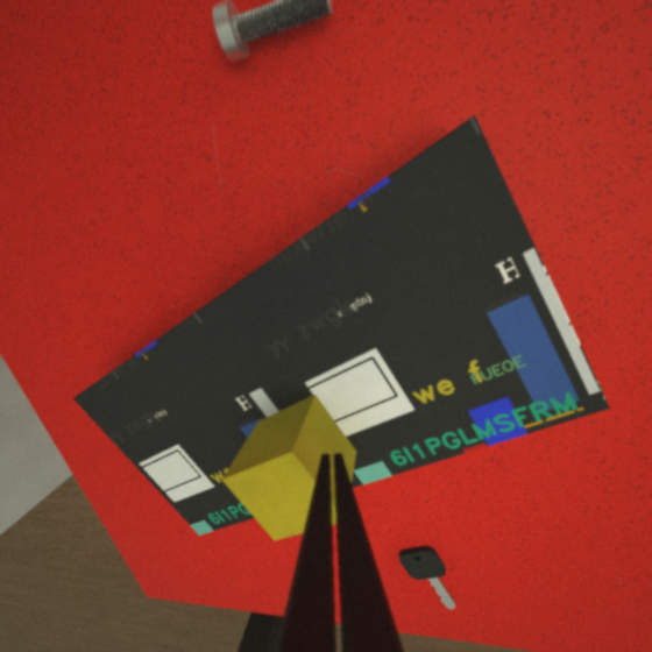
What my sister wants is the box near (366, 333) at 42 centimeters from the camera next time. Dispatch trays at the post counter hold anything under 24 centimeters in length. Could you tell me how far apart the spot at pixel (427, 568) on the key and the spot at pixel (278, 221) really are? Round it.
~23 centimeters.
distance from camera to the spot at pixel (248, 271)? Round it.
~15 centimeters.
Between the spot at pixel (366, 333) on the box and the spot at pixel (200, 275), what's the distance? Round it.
~9 centimeters.
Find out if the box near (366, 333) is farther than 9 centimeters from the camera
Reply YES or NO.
YES.
